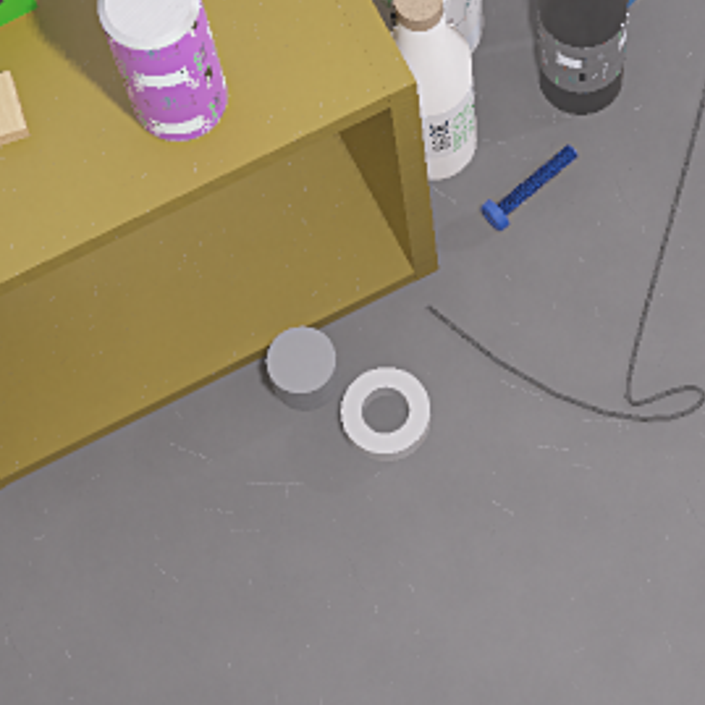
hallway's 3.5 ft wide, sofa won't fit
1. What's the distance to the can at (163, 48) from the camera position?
Roughly 4.4 ft.
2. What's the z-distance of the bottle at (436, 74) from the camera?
Roughly 5.4 ft.
